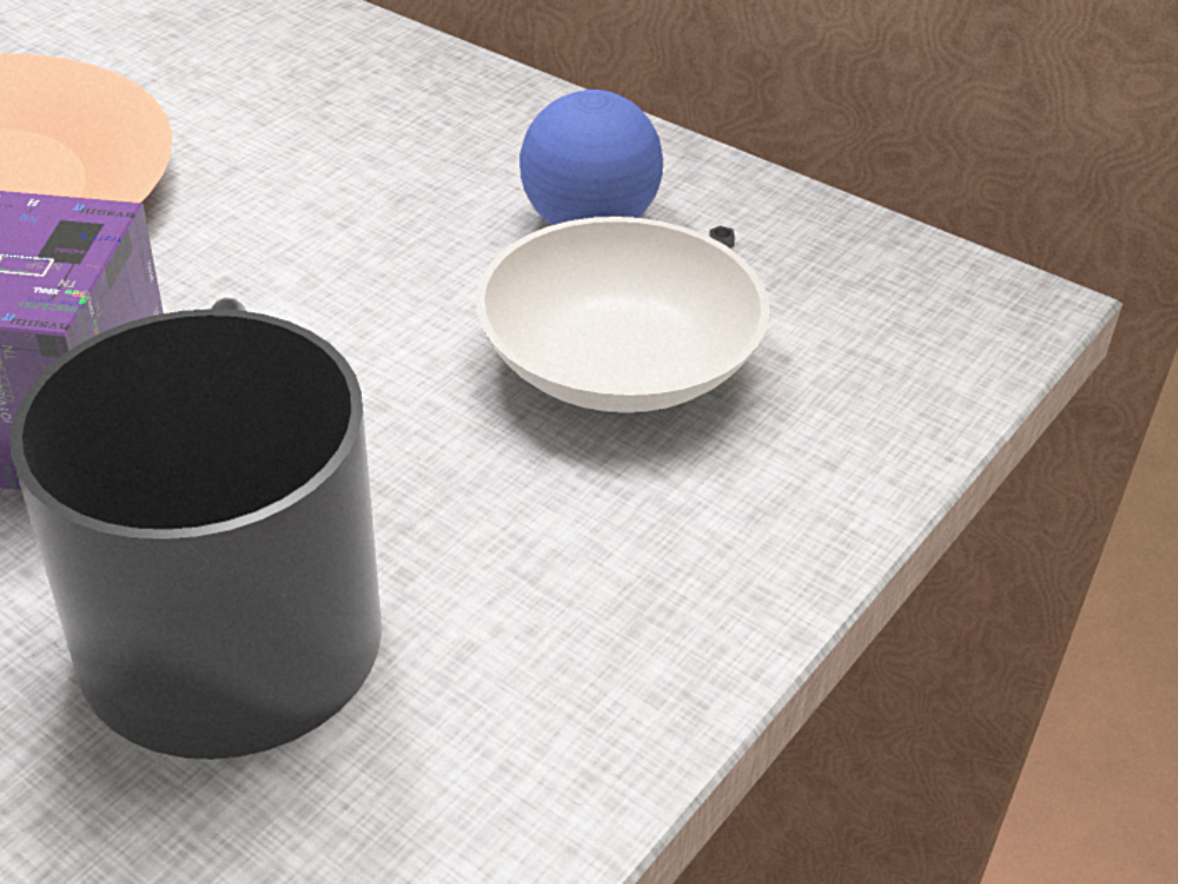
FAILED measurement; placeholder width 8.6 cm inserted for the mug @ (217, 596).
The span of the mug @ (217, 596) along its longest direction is 12.6 cm.
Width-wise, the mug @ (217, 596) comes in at 8.7 cm.
